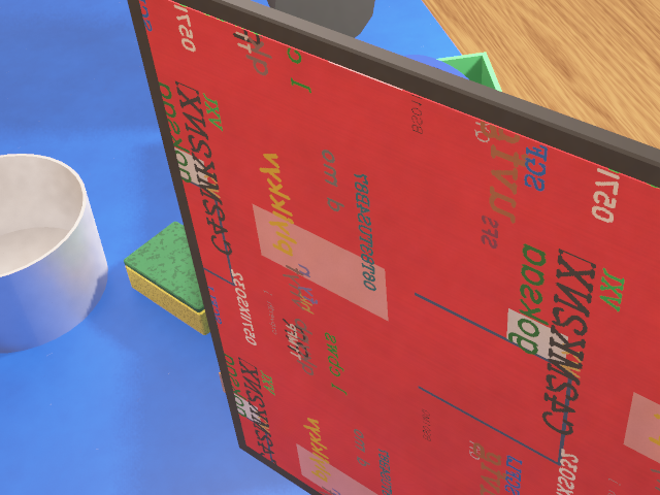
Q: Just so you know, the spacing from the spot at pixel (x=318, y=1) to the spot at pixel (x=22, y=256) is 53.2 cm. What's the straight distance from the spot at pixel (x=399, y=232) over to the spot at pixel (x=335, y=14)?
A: ~89.9 cm
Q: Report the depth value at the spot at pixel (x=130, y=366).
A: ~125.3 cm
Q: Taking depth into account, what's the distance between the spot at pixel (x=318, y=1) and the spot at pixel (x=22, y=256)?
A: 53.2 cm
